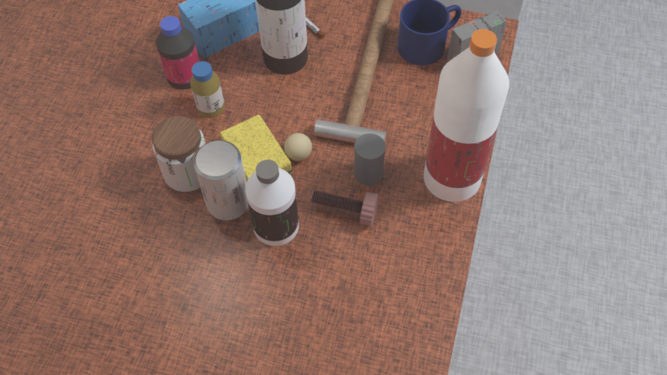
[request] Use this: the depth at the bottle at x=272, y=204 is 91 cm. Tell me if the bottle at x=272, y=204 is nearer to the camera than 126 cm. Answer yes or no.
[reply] Yes.
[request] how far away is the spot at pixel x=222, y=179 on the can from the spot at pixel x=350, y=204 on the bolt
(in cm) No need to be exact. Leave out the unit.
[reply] 17
